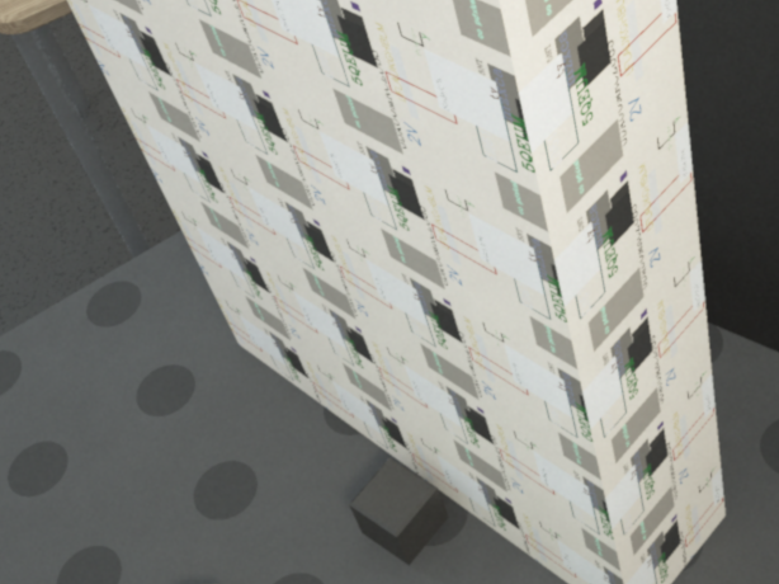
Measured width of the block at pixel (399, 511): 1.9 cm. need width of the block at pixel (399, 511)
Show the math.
Actual size = 1.9 cm (your figure)
Answer: 1.9 cm
